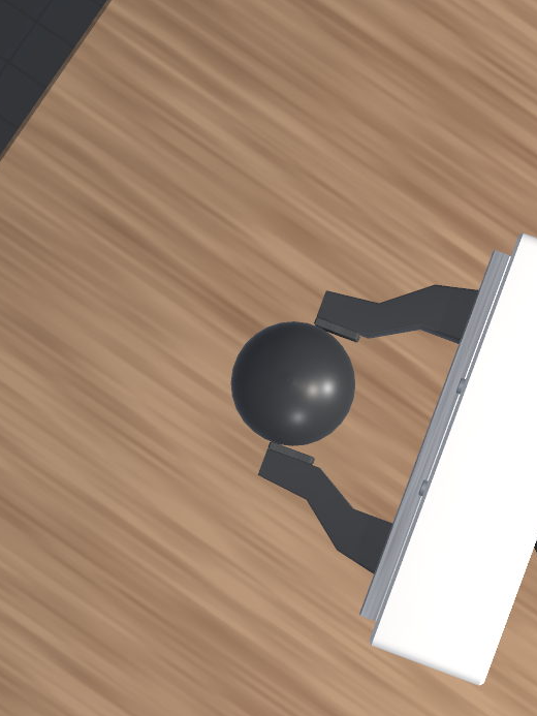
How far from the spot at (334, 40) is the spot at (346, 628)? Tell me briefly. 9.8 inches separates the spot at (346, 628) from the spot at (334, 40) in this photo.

Straight line: 9.8 inches.

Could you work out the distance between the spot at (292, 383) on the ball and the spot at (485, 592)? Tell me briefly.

Straight line: 3.5 inches.

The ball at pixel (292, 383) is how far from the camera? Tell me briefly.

Depth: 34.9 inches.

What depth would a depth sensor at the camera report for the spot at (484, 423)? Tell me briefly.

34.6 inches from the camera.

